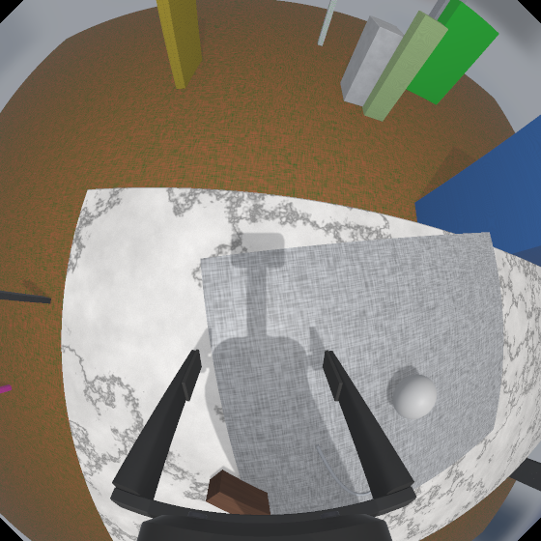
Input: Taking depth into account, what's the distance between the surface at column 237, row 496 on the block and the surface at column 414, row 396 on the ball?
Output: Roughly 17.1 centimetres
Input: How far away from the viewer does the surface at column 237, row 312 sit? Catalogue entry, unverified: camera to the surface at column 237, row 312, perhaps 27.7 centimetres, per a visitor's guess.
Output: Roughly 17.5 centimetres
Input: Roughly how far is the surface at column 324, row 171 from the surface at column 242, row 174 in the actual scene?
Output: Roughly 44 centimetres
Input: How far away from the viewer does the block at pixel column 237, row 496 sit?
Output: Roughly 12.3 centimetres
